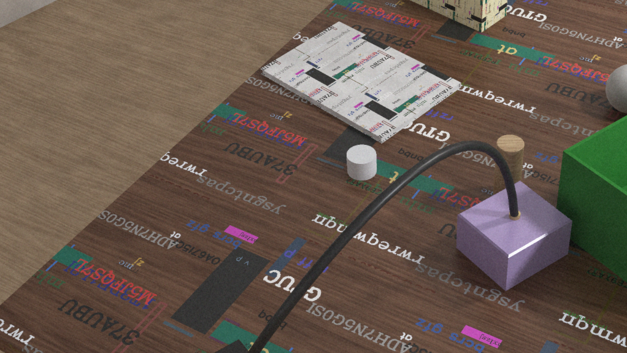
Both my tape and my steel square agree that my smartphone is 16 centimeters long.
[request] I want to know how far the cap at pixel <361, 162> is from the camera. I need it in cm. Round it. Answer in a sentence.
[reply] The distance between the lens and the cap at pixel <361, 162> is 133 centimeters.
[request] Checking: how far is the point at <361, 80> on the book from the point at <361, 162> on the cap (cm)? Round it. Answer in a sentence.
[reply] The straight-line distance between the point at <361, 80> on the book and the point at <361, 162> on the cap is 20 centimeters.
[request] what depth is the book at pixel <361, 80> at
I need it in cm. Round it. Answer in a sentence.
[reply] Measured from the camera, the book at pixel <361, 80> is 149 centimeters away.
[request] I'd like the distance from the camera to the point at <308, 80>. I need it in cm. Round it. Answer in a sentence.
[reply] The depth at the point at <308, 80> is 150 centimeters.
